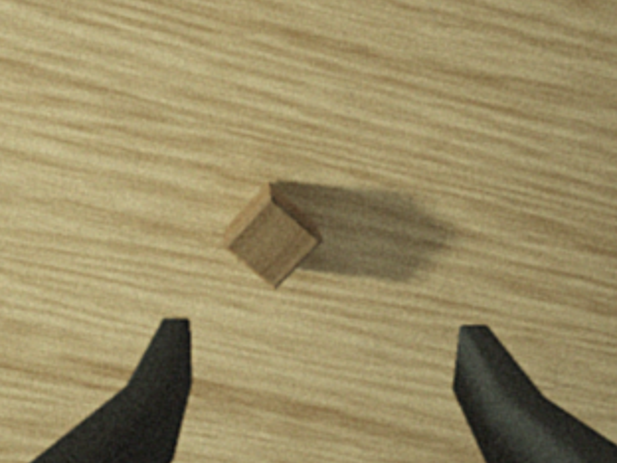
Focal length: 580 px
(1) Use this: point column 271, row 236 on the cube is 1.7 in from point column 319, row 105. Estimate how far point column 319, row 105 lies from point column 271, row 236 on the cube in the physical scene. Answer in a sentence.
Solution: Between point column 271, row 236 on the cube and point column 319, row 105, the distance is 1.7 in.
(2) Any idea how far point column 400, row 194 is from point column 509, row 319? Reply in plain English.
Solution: Straight-line distance, point column 400, row 194 to point column 509, row 319: 2.2 in.
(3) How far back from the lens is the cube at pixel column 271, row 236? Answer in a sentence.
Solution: The distance between the lens and the cube at pixel column 271, row 236 is 6.5 in.
